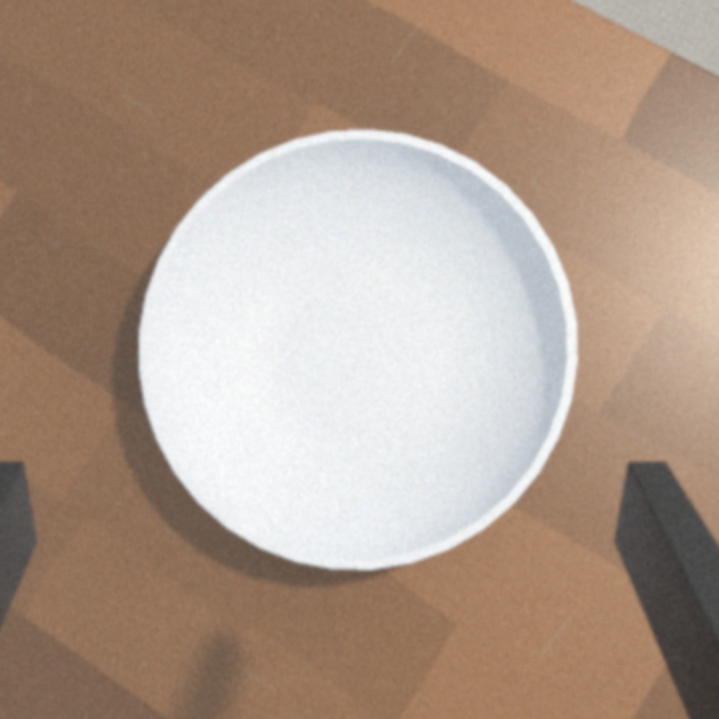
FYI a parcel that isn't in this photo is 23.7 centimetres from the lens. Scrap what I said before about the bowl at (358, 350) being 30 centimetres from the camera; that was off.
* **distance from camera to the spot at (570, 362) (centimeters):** 33
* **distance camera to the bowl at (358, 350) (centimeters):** 37.7
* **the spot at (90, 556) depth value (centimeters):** 38.6
